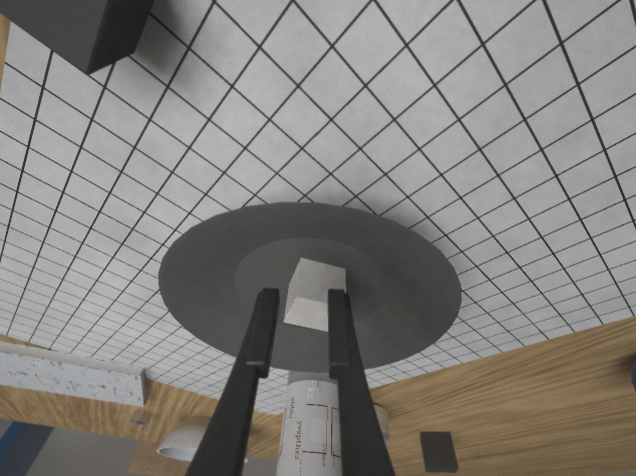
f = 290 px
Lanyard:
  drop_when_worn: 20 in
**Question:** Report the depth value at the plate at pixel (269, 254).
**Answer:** 6.8 in

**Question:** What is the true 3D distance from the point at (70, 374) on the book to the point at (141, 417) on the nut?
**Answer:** 6.8 in

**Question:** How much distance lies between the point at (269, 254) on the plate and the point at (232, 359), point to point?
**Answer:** 6.8 in

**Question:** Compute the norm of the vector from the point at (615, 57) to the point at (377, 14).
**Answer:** 3.3 in

